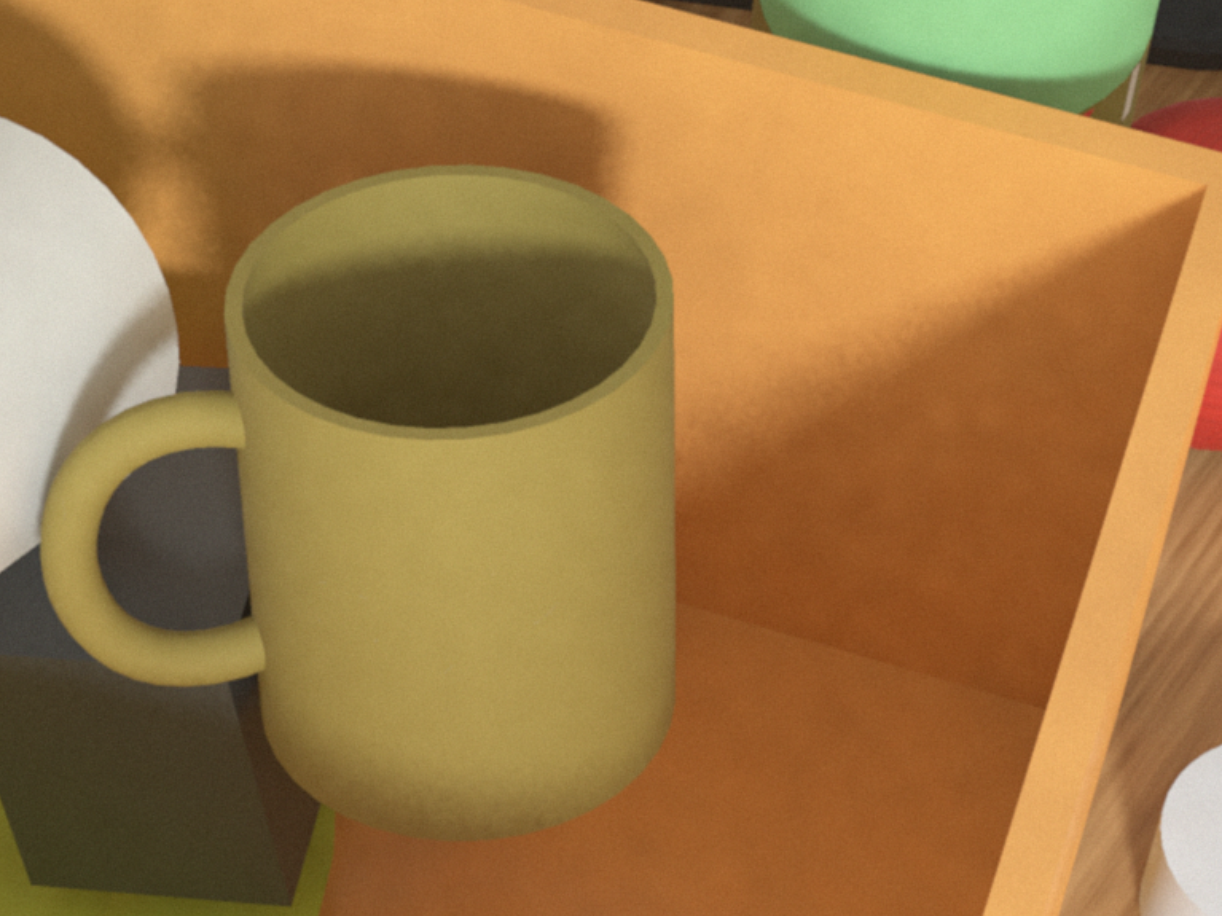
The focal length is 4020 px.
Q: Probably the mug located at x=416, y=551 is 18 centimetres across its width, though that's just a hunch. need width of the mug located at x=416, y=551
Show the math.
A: Depth ≈ 69.4 cm
Opposite edges: (45, 503), (674, 503)
Apparent size = 674 - 45 = 629 px
Actual size = depth * apparent size / focal length = 69.4 * 629 / 4020 = 10.9 cm
